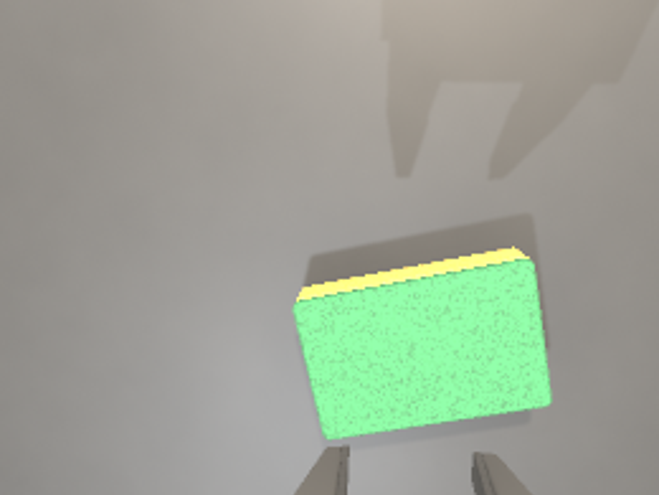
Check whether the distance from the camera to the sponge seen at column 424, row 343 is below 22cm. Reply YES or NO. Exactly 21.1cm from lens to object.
YES
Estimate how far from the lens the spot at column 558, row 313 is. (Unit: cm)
23cm.
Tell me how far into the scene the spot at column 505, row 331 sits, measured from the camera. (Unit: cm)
Depth: 20.7cm.
